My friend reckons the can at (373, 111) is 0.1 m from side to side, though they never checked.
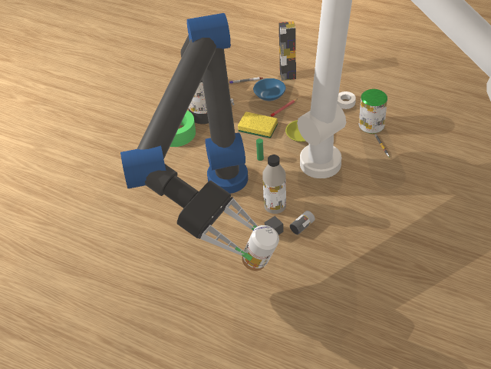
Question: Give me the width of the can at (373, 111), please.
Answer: 0.07 m.

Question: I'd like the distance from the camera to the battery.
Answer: 1.87 m.

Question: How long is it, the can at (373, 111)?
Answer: 0.12 m.

